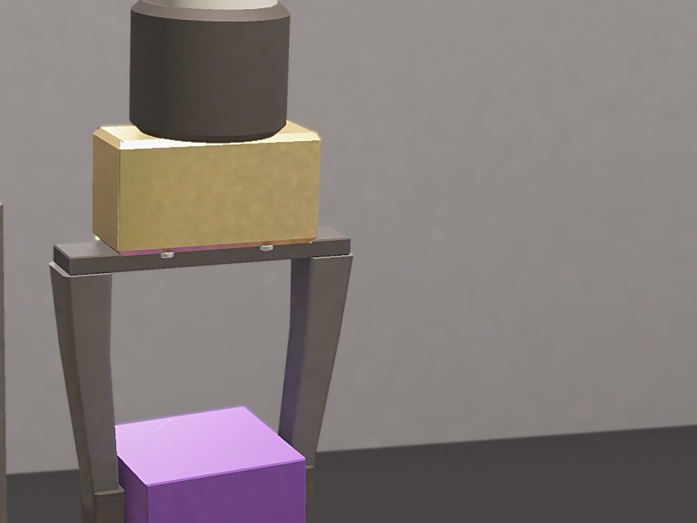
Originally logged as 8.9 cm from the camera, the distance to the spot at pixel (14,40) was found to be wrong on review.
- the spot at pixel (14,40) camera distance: 396.8 cm
